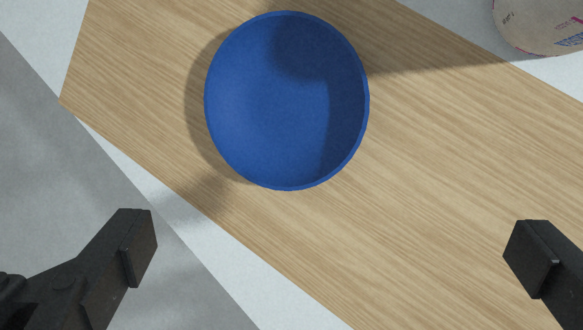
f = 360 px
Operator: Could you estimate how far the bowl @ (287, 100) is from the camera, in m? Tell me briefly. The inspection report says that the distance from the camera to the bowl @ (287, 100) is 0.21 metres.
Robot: The depth is 0.21 metres.
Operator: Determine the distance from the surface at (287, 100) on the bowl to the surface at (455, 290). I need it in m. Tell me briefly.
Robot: 0.141 metres
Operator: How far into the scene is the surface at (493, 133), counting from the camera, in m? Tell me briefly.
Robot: The depth is 0.18 metres.
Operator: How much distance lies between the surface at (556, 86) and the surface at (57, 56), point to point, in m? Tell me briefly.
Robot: 0.315 metres
